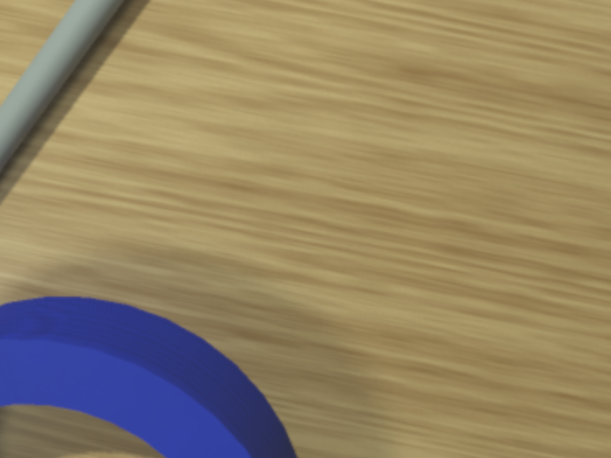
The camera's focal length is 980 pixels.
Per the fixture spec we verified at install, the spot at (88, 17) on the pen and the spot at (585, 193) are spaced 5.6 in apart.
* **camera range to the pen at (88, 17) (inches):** 10.2
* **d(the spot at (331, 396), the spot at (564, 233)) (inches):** 3.3
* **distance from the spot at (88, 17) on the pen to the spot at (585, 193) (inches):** 5.6
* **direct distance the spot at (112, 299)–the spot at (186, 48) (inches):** 3.1
